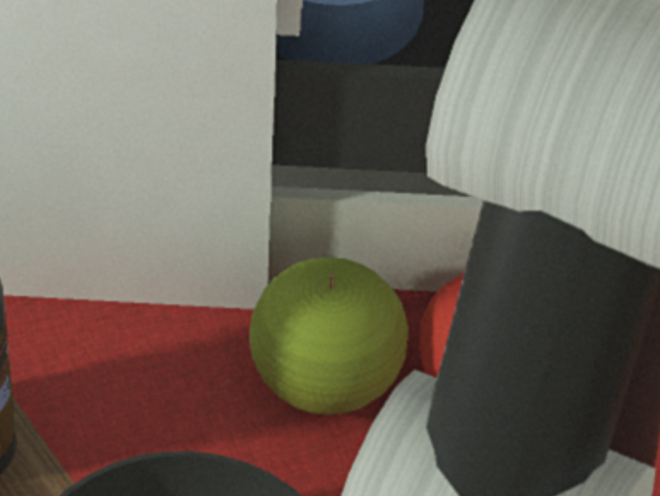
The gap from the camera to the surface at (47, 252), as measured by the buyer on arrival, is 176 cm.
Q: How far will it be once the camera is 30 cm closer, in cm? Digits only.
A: 146
